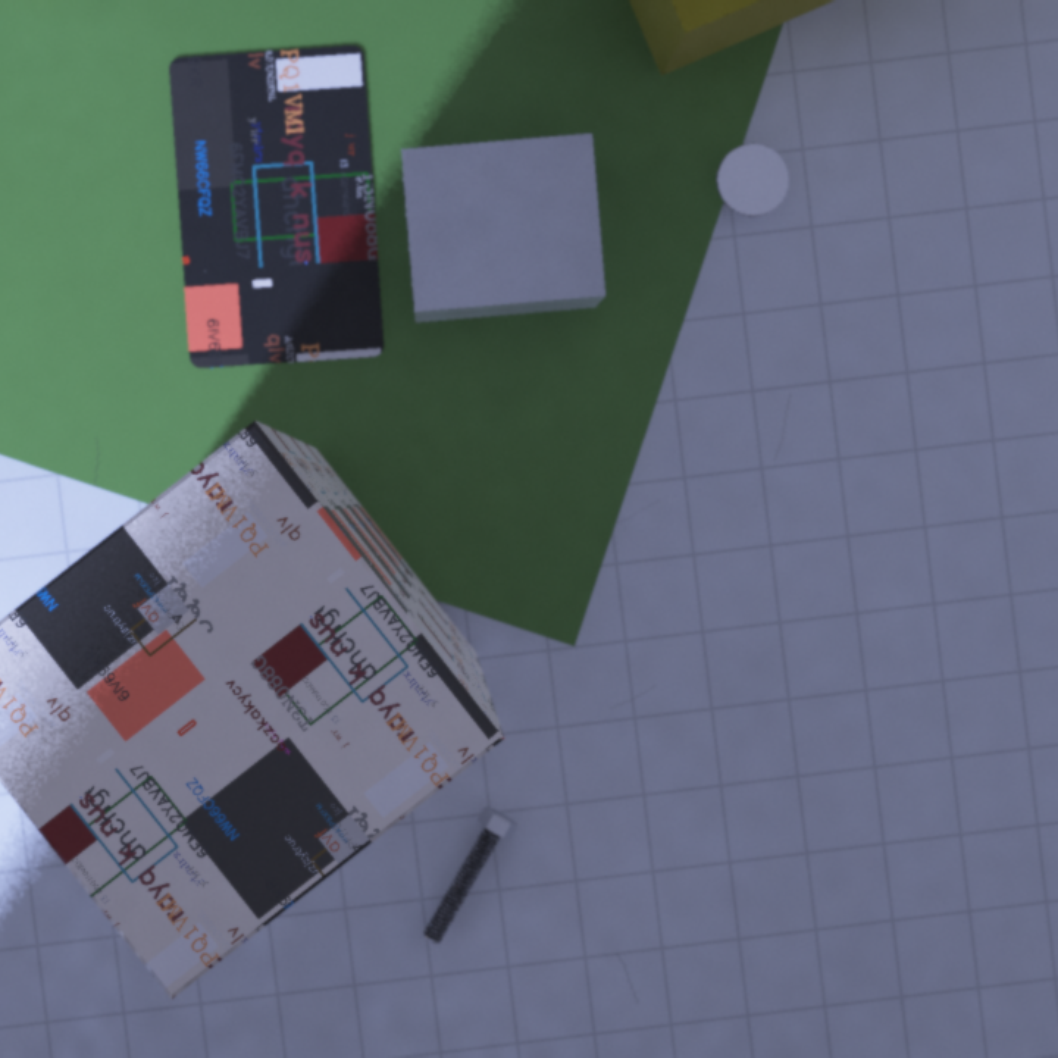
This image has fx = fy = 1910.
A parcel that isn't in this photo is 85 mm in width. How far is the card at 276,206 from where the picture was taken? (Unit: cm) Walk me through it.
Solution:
Physical size ≈ 5.4 cm
Edge pixels: (180, 213), (373, 200)
Size in the image = √((373 - 180)² + (213 - 200)²) = 193 px
Depth = focal length · physical size / size in the image = 1910 · 5.4 / 193 = 53.4 cm
